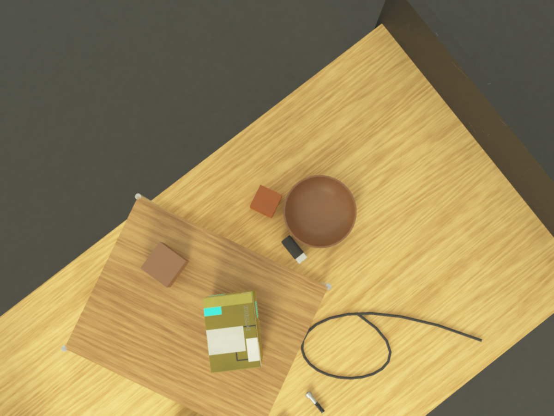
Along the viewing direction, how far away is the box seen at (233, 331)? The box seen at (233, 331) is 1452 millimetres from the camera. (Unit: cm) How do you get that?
Distance from the camera ≈ 145.2 cm, as given
Answer: 145.2 cm
